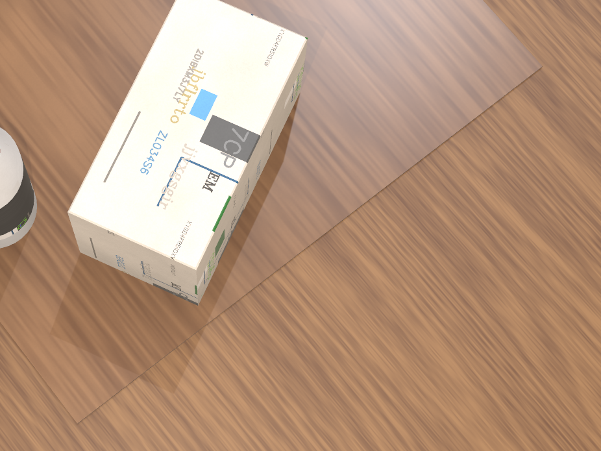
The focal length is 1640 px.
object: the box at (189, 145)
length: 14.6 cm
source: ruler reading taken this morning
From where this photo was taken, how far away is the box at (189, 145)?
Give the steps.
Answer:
Physical span = 14.6 cm (from the question)
Edge pixels: (126, 272), (249, 13)
Span in pixels = √((249 − 126)² + (272 − 13)²) = 287 px
Distance = focal length × physical span ÷ span in pixels = 1640 × 14.6 ÷ 287 = 83.4 cm
